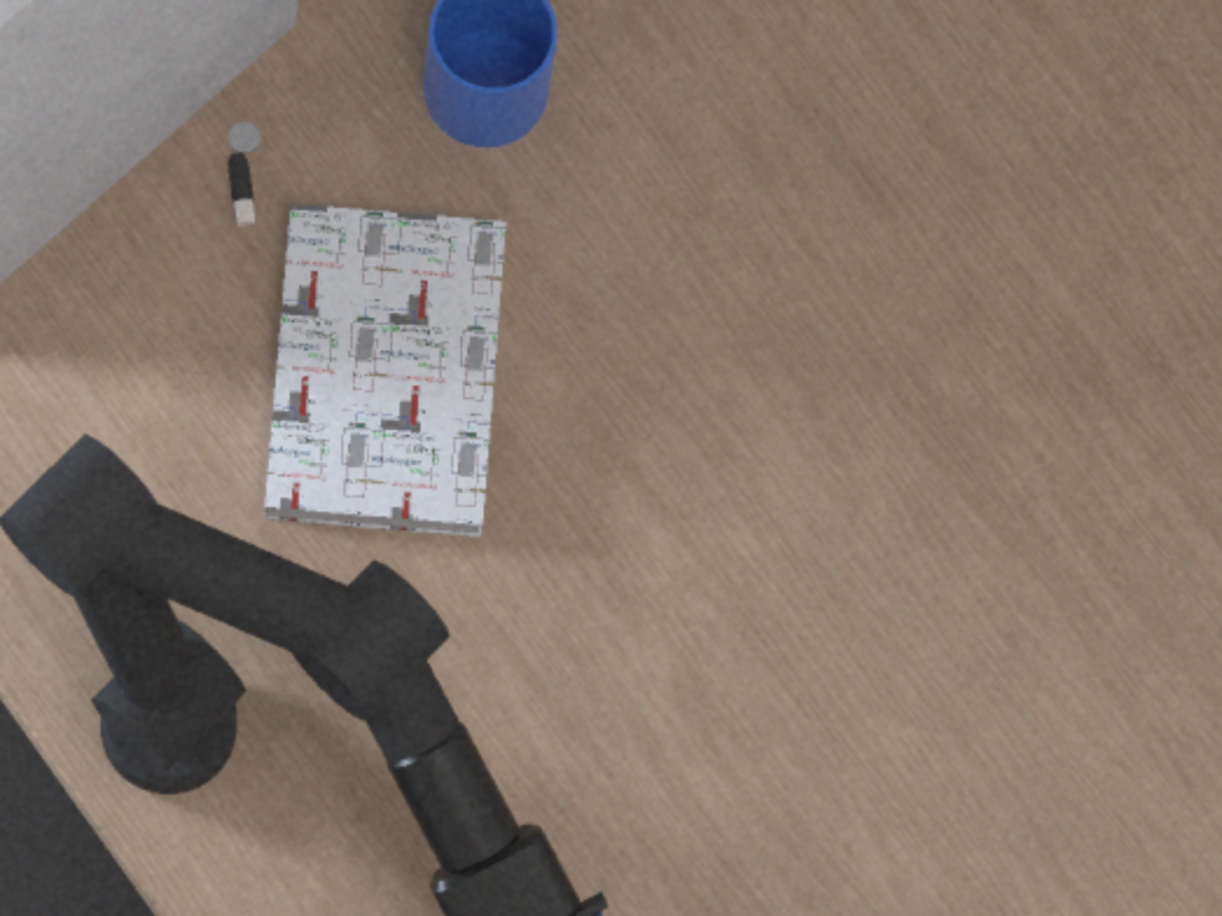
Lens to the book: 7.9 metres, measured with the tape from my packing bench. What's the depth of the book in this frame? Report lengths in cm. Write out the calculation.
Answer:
Depth ≈ 790.0 cm, as given
Answer: 790.0 cm
